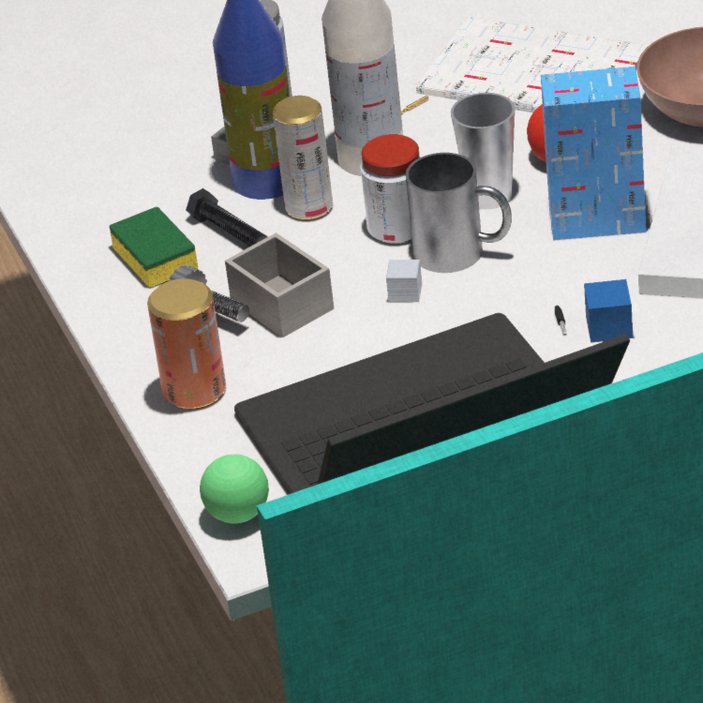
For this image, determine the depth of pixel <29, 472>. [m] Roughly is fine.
4.1 metres
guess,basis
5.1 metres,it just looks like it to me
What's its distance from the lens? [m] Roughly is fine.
4.1 metres
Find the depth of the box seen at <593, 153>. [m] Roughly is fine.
3.1 metres
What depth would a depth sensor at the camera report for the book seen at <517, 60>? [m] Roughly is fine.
3.5 metres
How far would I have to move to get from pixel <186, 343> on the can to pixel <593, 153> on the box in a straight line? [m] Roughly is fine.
0.5 metres
